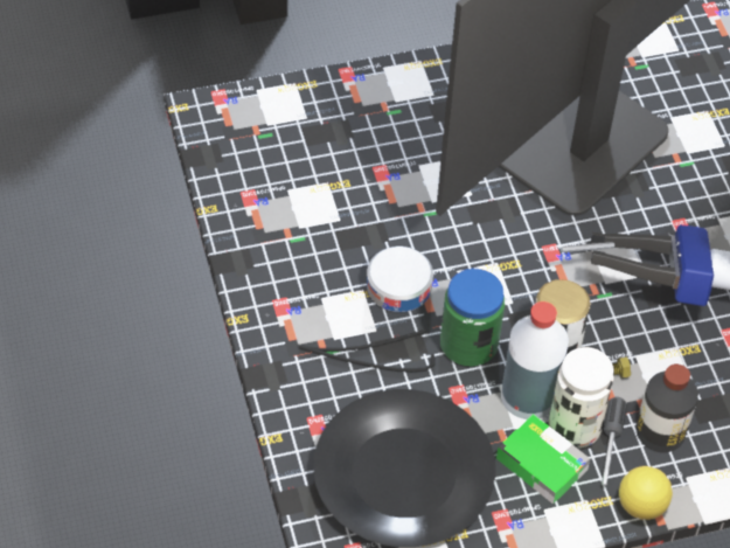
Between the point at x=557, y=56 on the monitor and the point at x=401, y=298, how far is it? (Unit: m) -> ~0.36 m
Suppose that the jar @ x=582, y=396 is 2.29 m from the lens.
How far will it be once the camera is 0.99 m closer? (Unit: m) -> 1.3 m
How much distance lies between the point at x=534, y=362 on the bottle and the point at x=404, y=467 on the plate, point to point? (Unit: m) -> ~0.21 m
